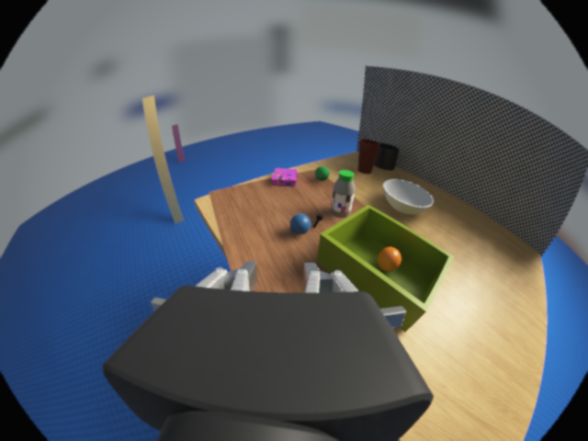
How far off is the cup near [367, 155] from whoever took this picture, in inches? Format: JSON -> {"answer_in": 23.3}
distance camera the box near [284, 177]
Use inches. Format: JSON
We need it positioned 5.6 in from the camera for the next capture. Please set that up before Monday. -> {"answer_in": 21.4}
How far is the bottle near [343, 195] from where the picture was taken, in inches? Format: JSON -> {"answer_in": 15.9}
